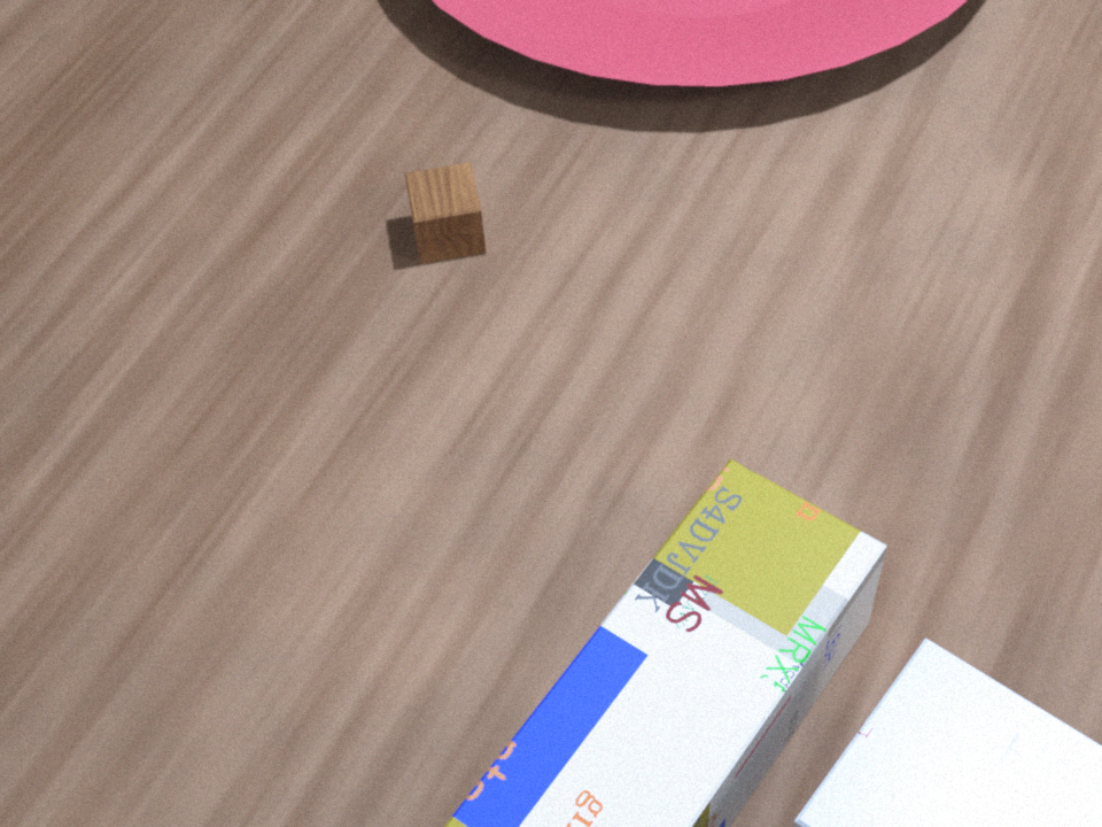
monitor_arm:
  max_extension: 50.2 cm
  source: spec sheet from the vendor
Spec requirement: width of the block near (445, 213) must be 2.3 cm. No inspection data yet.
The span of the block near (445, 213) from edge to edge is 2 cm.
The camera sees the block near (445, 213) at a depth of 48.1 cm.
